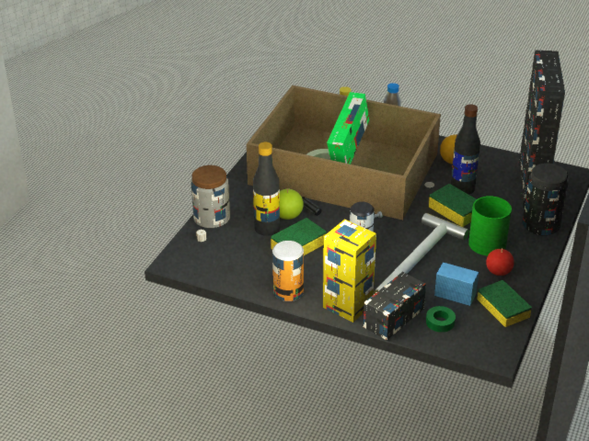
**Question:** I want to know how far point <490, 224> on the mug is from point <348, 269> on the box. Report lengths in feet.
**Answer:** 1.3ft

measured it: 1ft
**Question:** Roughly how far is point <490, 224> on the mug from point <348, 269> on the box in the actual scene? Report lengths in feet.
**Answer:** 1ft

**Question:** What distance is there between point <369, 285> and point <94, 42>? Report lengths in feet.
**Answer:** 7.4ft

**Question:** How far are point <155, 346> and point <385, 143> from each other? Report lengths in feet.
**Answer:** 2.5ft

